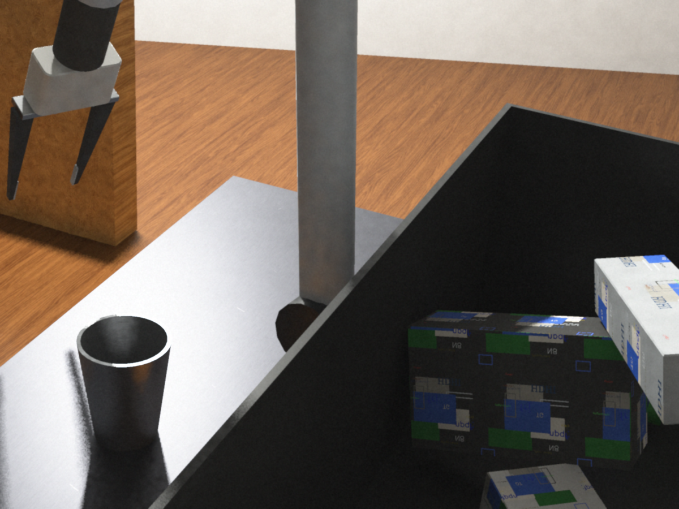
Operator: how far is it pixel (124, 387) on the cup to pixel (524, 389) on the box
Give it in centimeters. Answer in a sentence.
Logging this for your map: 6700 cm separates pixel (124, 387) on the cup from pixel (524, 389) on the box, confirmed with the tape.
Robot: 6700 cm can't be right. It looks like about 28.5 cm.
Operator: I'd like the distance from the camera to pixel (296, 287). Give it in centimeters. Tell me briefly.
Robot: 102.8 cm or so.
